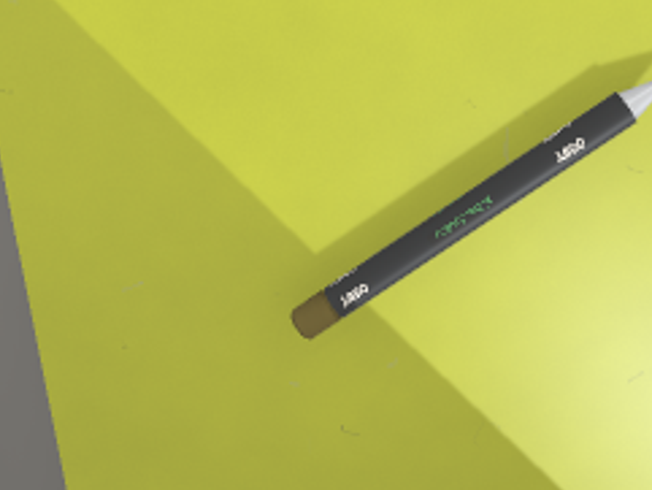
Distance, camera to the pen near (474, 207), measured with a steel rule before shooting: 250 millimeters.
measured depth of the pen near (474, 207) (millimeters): 250
